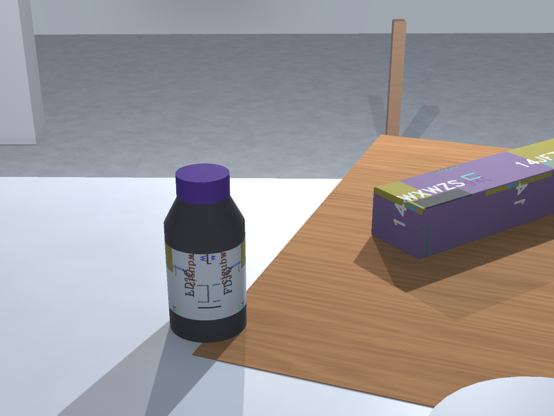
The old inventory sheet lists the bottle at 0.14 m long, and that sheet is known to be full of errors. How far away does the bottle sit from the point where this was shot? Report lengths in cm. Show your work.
Physical span ≈ 10.2 cm
Edge pixels: (202, 163), (207, 342)
Span in the image = √((207 − 202)² + (342 − 163)²) = 179 px
Focal length ≈ 850 px
Depth = focal length × physical span ÷ span in the image = 850 × 10.2 ÷ 179 = 48.4 cm
